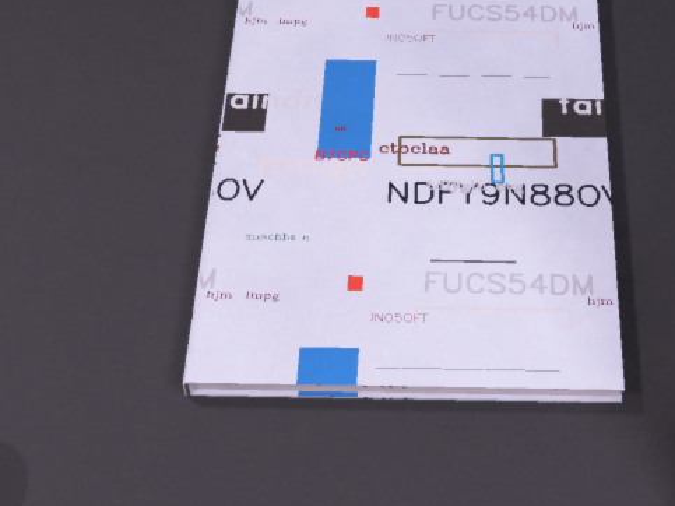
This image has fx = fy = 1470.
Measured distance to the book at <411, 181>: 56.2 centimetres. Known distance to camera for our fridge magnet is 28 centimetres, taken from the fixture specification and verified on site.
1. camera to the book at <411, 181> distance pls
56.2 centimetres.
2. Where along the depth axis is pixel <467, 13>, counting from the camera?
It's 61.2 centimetres away.
